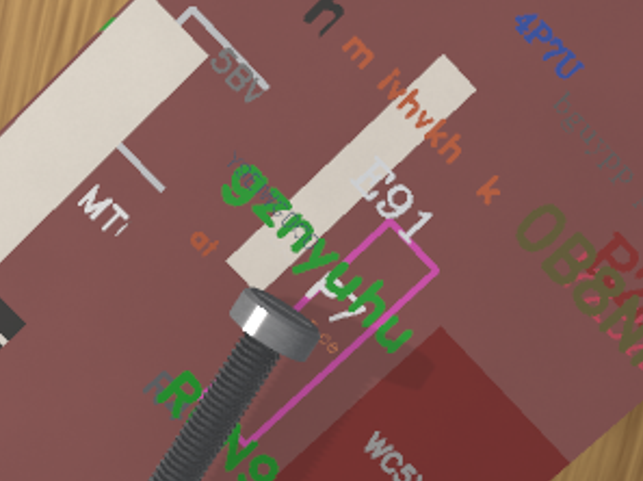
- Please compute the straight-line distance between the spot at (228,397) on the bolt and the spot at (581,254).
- Around 81 mm, point to point.
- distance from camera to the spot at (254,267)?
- The spot at (254,267) sits about 266 mm away.
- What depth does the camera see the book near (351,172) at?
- Around 264 mm.
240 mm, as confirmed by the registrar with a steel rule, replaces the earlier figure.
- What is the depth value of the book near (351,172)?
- Using the given value, 240 mm.
